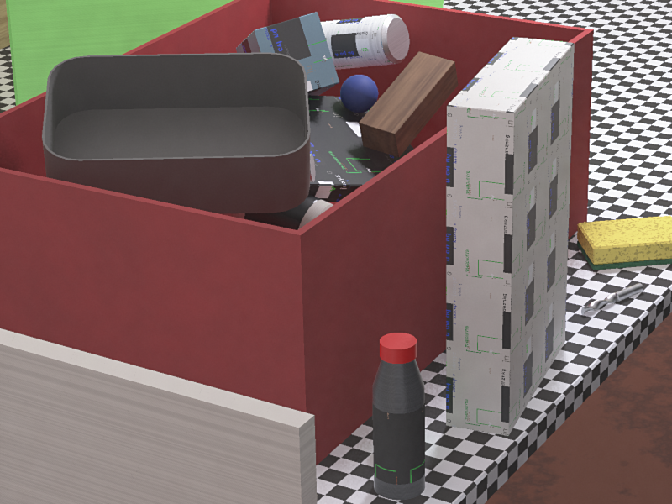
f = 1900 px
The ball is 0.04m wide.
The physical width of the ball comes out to 0.04m.
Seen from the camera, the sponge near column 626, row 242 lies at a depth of 2.05m.
